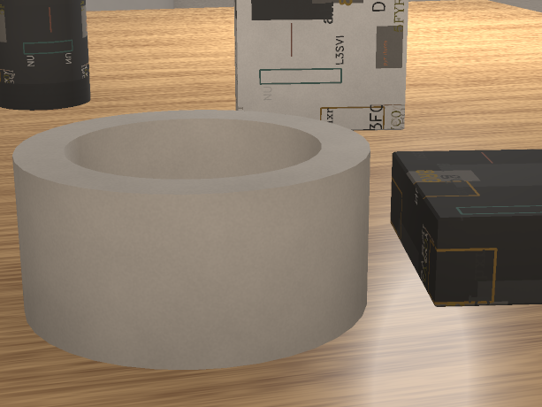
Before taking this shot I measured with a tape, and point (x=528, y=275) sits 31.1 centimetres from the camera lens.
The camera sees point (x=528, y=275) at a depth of 31.1 centimetres.
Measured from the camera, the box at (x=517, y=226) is 30.6 centimetres away.
